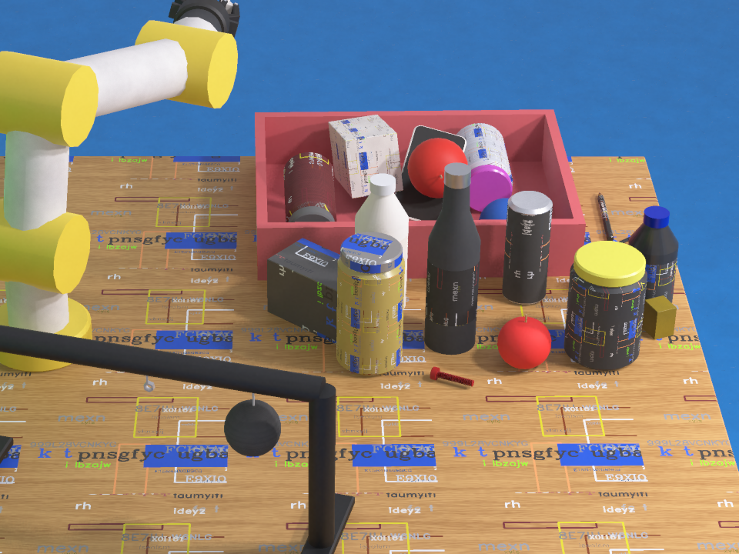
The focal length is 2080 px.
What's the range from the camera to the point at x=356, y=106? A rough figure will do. 4.4 metres
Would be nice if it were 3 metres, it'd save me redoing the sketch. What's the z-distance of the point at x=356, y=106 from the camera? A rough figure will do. 4.4 metres
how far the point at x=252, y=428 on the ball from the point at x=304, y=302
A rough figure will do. 0.4 metres
